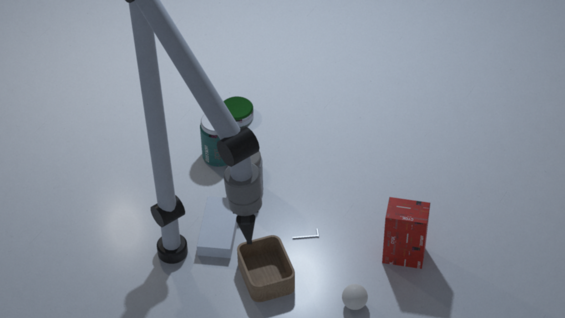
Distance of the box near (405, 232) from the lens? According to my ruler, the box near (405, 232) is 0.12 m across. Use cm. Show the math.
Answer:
Real span ≈ 12.0 cm, as given
Endpoints: (384, 230), (426, 235)
Span in the image = √((426 − 384)² + (235 − 230)²) = 42 px
Focal length ≈ 1250 px
Distance = focal length × real span ÷ span in the image = 1250 × 12.0 ÷ 42 = 357.1 cm
